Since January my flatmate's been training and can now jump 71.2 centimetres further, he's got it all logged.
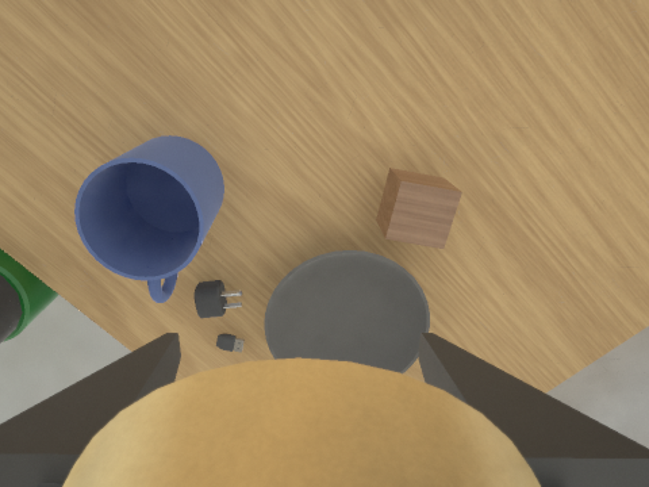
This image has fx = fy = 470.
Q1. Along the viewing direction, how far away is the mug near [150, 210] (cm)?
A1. 40.7 centimetres.

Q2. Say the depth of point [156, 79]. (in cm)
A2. 37.2 centimetres.

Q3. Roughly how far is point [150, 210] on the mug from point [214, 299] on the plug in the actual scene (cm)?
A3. 9.8 centimetres.

